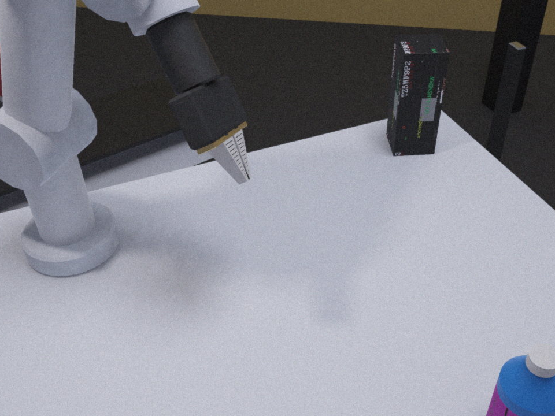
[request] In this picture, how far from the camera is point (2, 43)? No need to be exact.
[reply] The distance from the camera to point (2, 43) is 69 centimetres.
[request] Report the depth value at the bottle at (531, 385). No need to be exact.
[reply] The scene depth at the bottle at (531, 385) is 59 centimetres.
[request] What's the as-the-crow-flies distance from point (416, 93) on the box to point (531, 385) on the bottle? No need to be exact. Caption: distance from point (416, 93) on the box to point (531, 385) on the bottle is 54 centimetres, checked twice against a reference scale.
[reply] The distance from point (416, 93) on the box to point (531, 385) on the bottle is 54 centimetres.
